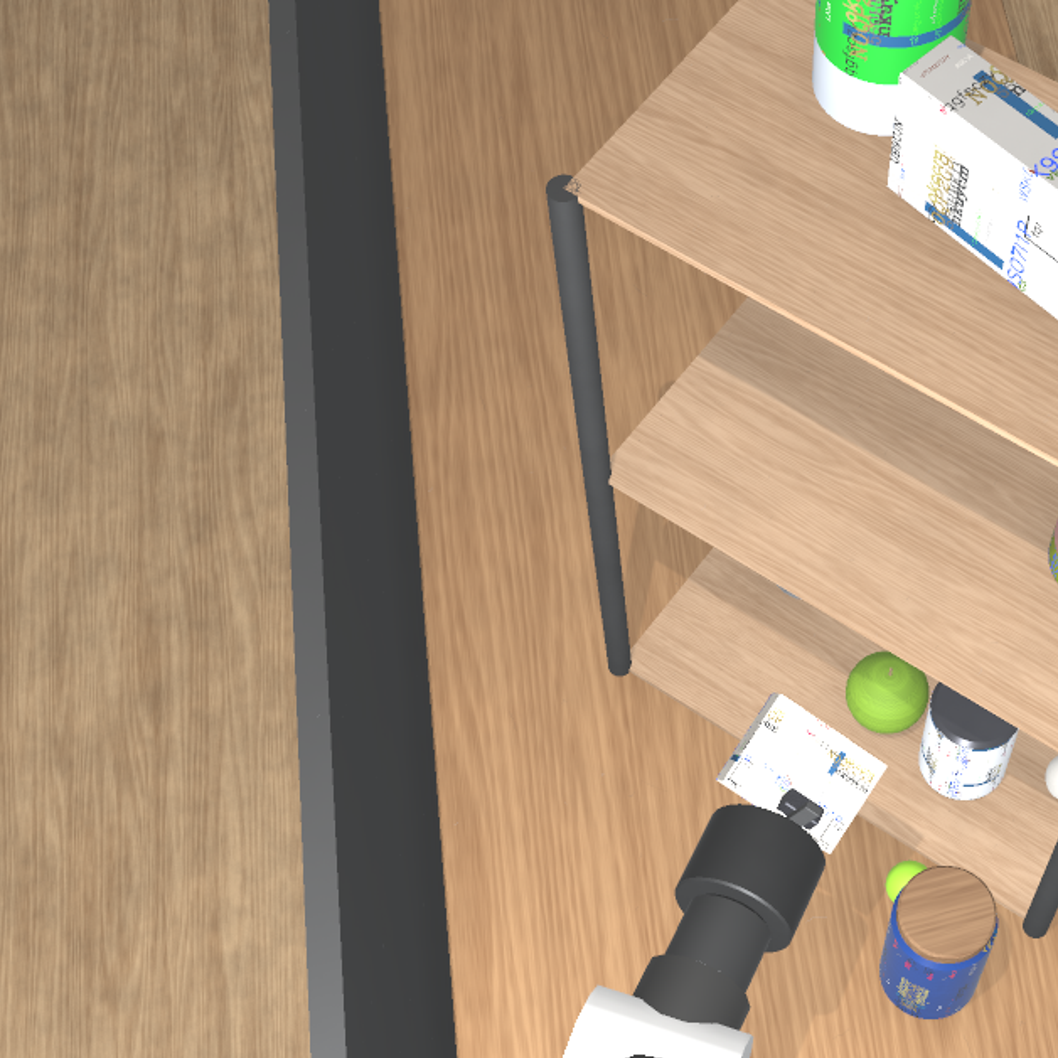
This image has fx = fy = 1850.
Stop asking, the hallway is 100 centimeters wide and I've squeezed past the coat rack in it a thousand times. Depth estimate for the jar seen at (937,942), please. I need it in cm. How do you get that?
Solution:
True size ≈ 7.5 cm
Endpoints: (888, 925), (985, 958)
Size in the image = sqrt((985 - 888)^2 + (958 - 925)^2) = 102 px
Distance = focal length * true size / size in the image = 1850 * 7.5 / 102 = 136.0 cm
